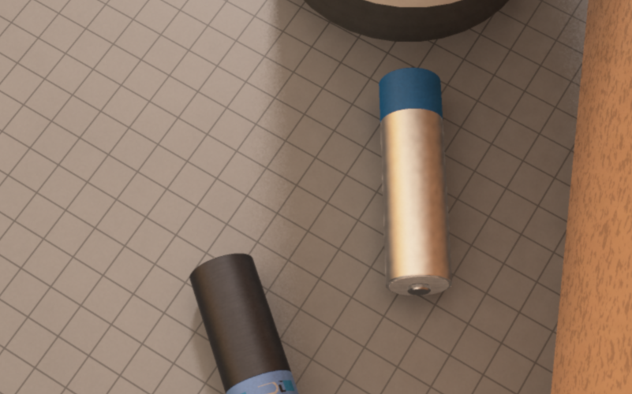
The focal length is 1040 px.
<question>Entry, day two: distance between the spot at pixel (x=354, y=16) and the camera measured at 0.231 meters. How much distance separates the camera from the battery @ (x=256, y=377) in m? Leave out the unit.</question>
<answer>0.192</answer>
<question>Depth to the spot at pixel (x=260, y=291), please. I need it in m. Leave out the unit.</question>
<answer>0.202</answer>
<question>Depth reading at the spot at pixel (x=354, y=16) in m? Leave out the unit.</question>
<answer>0.231</answer>
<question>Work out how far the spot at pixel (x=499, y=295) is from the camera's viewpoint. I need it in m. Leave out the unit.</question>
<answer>0.212</answer>
